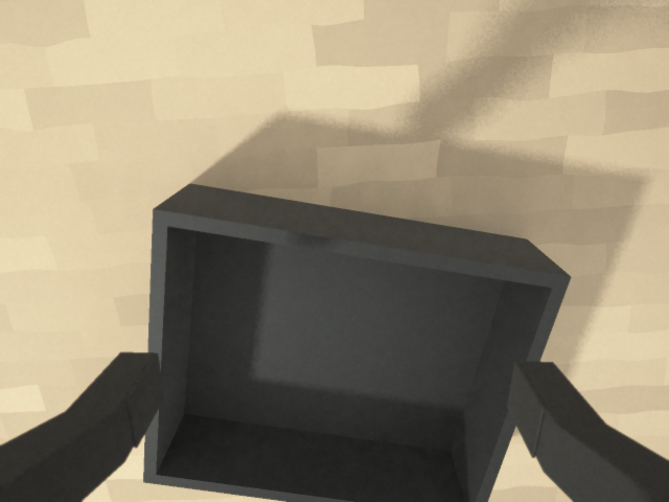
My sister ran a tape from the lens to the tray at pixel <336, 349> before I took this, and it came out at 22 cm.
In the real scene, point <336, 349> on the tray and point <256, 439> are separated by 5.8 cm, point to point.
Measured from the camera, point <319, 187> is 19.7 cm away.
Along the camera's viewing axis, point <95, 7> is 17.4 cm out.
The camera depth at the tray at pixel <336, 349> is 22 cm.
